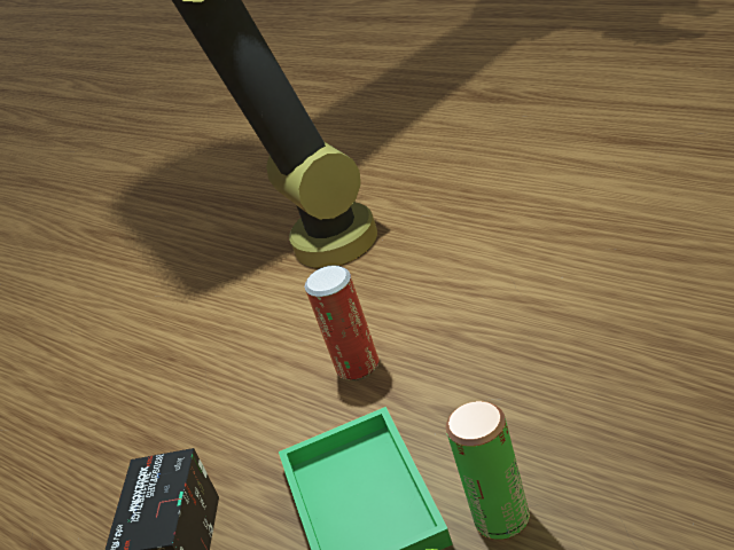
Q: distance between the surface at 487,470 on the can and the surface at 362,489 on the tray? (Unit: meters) 0.192 m.
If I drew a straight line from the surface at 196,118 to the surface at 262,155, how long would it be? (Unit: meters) 0.264 m.
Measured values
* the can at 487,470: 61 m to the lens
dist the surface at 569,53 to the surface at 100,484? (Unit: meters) 1.062 m.
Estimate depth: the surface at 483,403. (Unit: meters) 0.886 m.
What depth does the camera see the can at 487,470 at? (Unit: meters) Roughly 0.871 m. The 61 m figure must have the wrong number or unit.
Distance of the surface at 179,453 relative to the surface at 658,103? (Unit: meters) 0.898 m.
